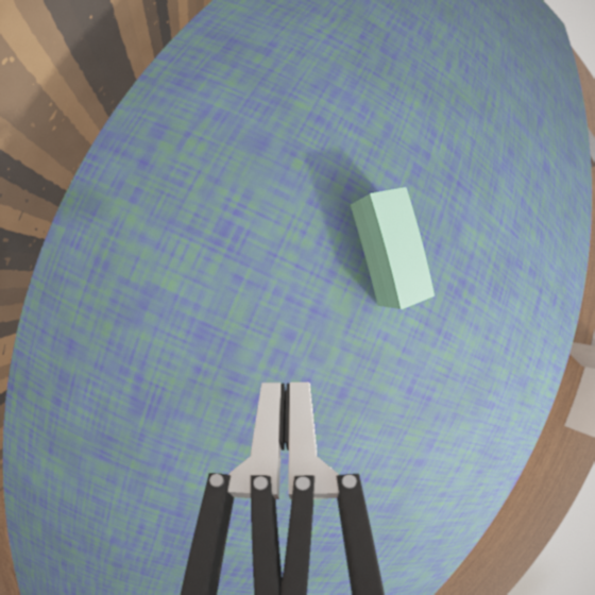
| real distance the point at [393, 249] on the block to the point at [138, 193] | 18.1 cm |
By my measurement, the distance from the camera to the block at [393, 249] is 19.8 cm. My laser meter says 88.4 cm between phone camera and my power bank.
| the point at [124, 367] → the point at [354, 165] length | 23 cm |
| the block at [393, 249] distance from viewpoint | 19.8 cm |
